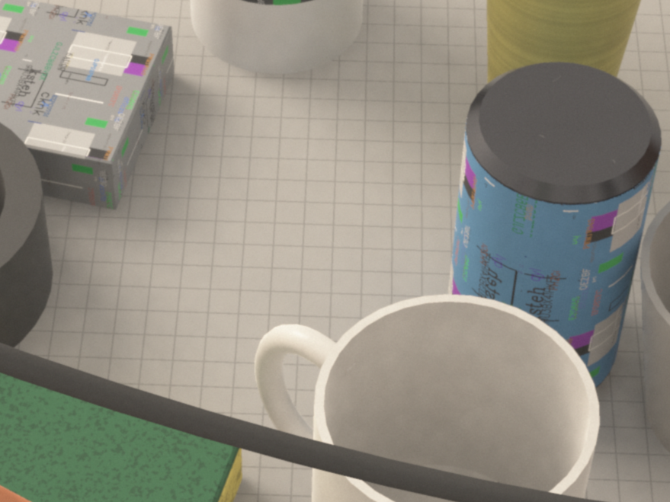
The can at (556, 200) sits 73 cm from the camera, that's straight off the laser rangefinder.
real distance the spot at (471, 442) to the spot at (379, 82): 22.9 cm
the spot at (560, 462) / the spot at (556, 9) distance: 19.8 cm
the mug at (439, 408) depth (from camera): 77.8 cm
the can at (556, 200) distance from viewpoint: 73 cm
